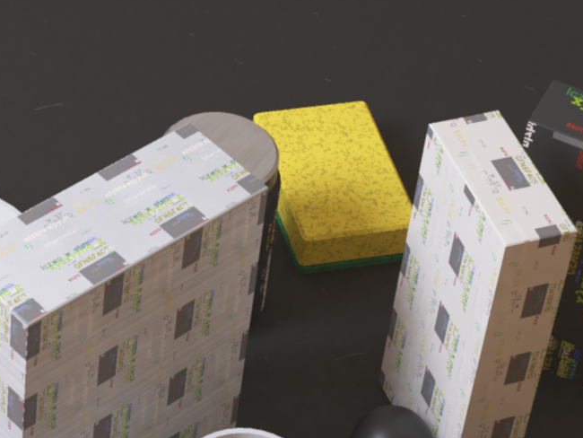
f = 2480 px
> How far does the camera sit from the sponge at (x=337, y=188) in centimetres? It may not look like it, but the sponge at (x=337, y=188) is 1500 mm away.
150 centimeters.
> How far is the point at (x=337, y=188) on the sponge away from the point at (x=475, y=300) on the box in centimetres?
23.7 centimeters.
